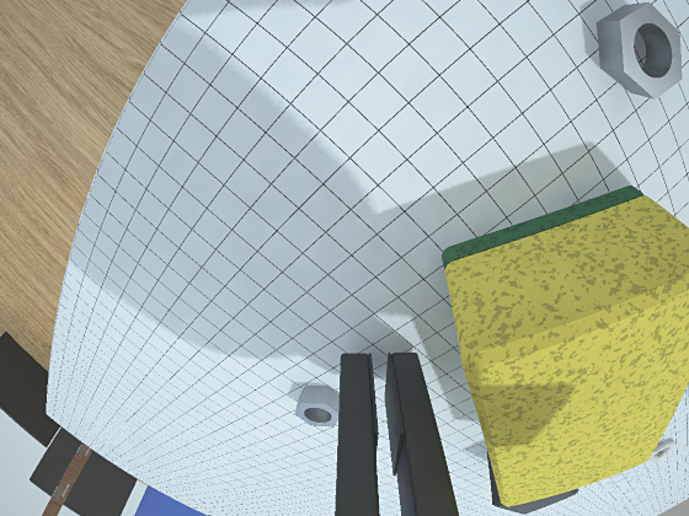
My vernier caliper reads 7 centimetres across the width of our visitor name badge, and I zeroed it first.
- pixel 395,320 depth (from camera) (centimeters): 10
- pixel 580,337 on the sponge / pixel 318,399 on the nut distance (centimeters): 9
